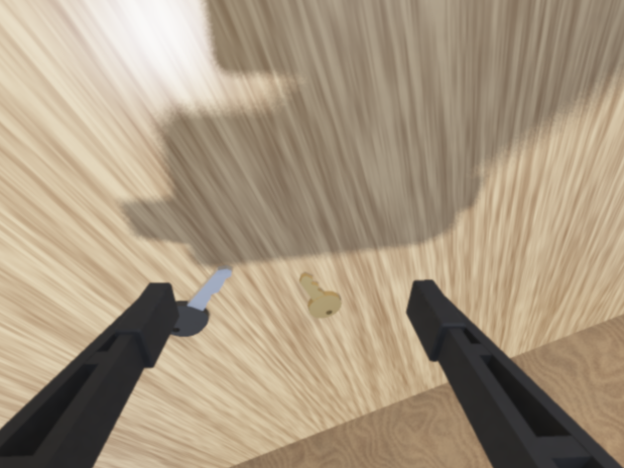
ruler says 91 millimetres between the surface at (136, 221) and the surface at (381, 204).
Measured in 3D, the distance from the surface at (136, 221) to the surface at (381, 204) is 91 millimetres.
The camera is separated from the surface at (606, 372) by 401 millimetres.
